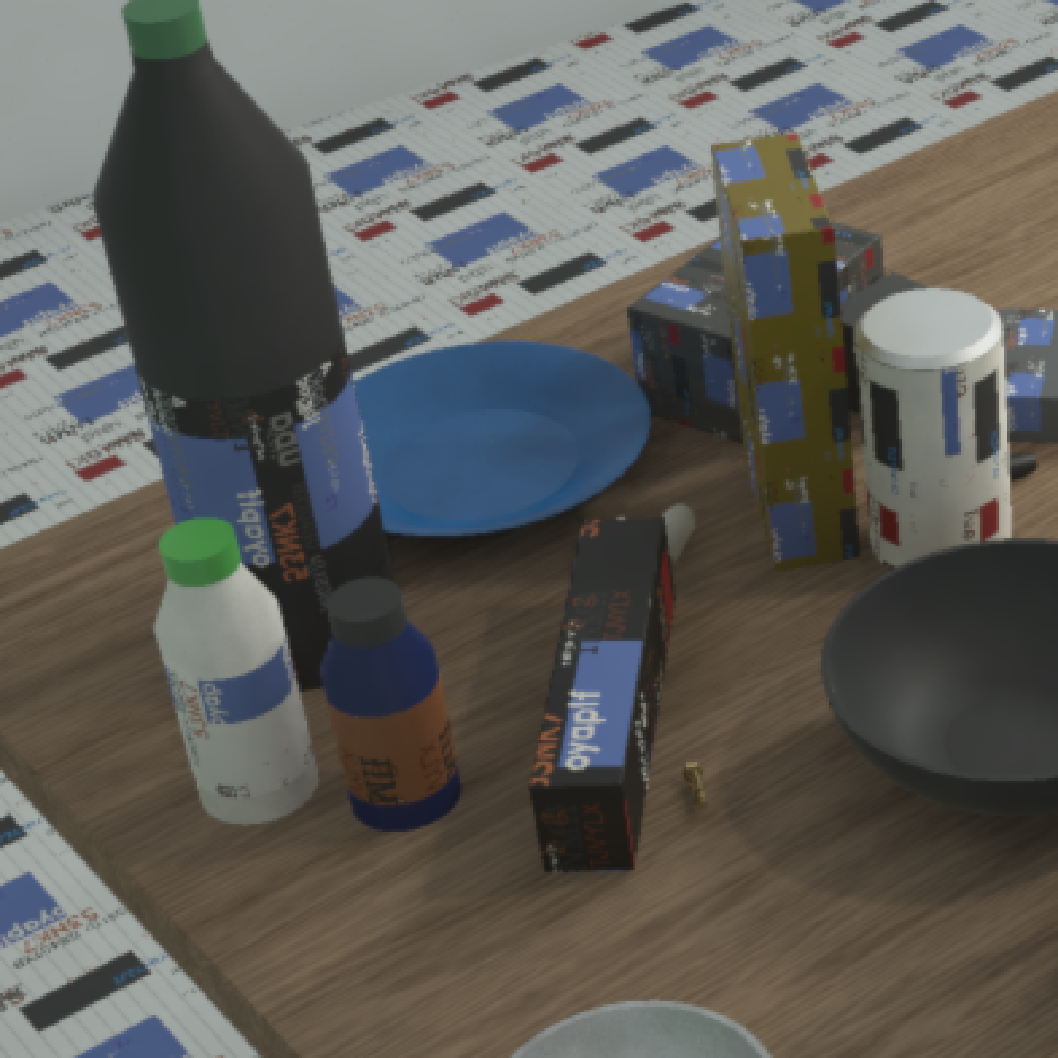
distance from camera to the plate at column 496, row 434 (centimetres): 143
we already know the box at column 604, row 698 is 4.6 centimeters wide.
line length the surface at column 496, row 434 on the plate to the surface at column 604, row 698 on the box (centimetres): 28.9
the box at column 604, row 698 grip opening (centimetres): 4.6
